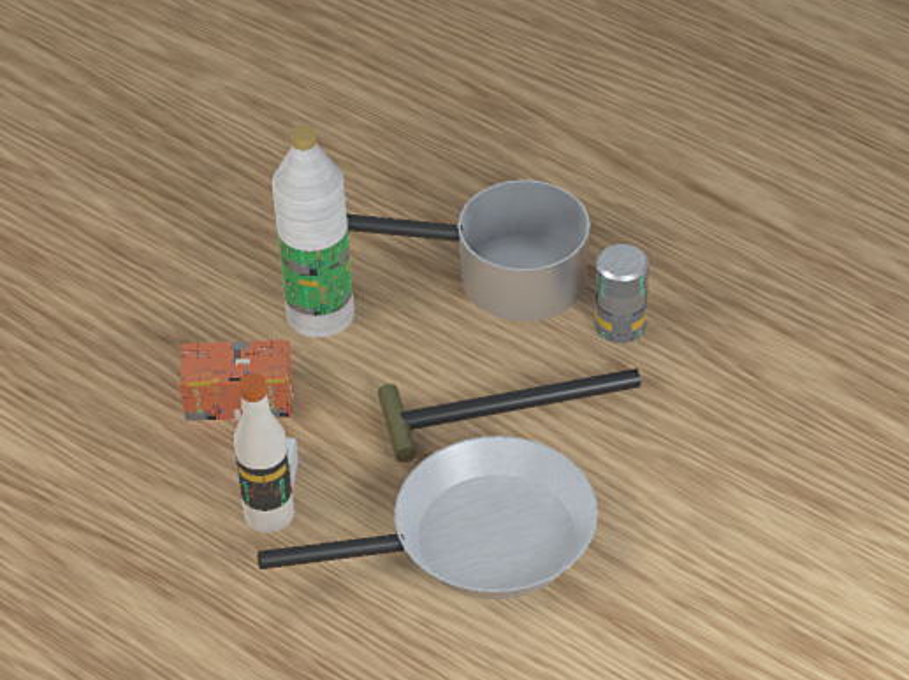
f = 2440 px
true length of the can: 0.4 feet
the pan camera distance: 9.6 feet
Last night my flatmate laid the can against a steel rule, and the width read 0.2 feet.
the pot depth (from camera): 10.5 feet
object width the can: 0.2 feet
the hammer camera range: 9.8 feet
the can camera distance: 9.9 feet
